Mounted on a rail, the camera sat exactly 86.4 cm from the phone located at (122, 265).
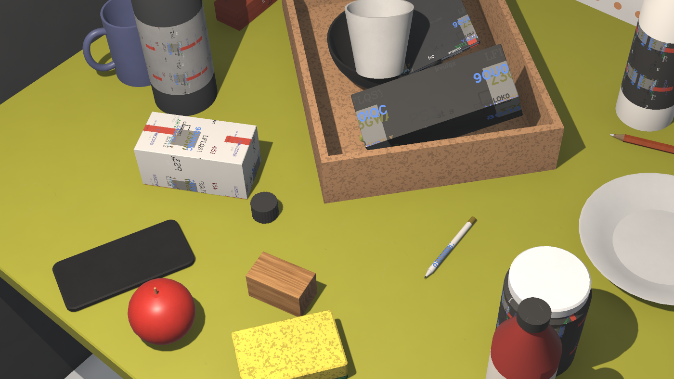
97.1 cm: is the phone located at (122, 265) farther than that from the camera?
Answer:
no
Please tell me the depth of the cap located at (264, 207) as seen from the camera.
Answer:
89 cm
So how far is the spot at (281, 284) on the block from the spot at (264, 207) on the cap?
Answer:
10.1 cm
